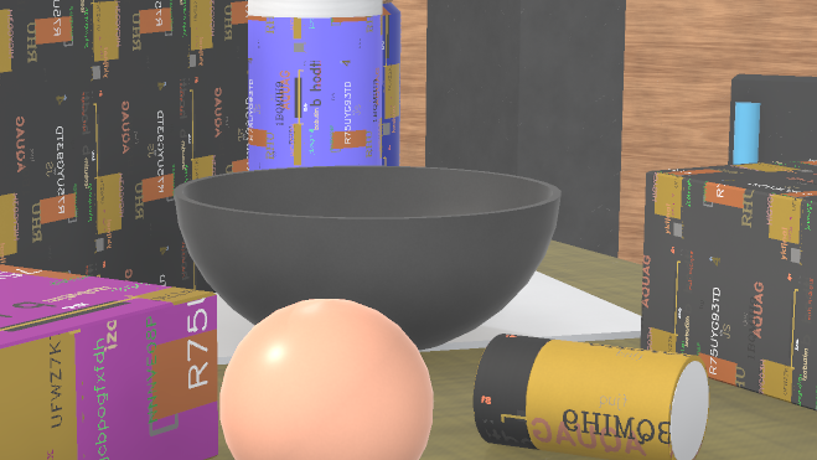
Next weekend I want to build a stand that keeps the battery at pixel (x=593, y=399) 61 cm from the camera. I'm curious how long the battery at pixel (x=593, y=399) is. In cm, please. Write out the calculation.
Depth ≈ 64.2 cm
Endpoints: (474, 385), (709, 415)
Size in pixels = sqrt((709 - 474)^2 + (415 - 385)^2) = 237 px
Focal length ≈ 2210 px
Real size = depth * size in pixels / focal length = 64.2 * 237 / 2210 = 6.9 cm
